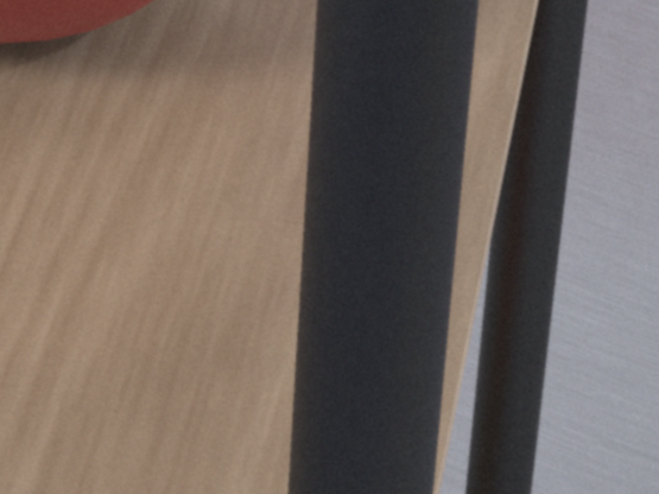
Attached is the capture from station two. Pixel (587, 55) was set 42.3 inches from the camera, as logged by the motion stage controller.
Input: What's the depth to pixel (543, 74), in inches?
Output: 29.9
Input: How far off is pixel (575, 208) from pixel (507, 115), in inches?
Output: 14.5
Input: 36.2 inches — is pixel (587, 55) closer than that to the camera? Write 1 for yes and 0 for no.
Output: 0
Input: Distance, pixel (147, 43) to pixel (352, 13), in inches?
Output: 12.5
